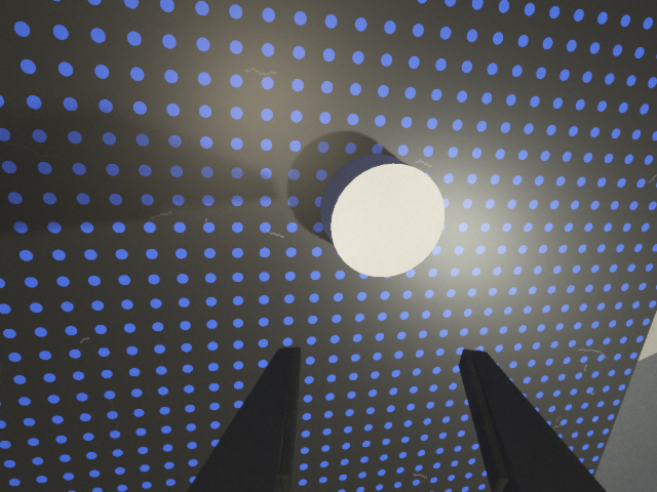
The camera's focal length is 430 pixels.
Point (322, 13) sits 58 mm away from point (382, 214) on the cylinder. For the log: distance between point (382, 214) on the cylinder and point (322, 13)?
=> 58 mm
